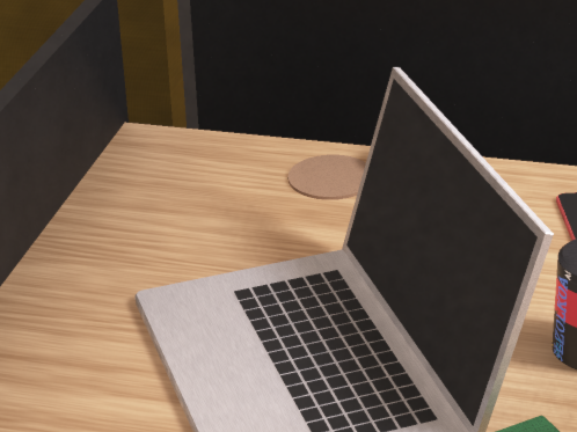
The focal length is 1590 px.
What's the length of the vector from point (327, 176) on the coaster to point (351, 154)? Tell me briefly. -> About 0.2 feet apart.
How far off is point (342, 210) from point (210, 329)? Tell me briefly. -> roughly 0.9 feet
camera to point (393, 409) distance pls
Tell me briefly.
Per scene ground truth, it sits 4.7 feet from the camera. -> It's 4.7 feet, as stated.
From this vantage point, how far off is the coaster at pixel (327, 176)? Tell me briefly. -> 6 feet from the camera.
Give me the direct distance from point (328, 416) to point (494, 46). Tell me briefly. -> I get 2.8 feet.
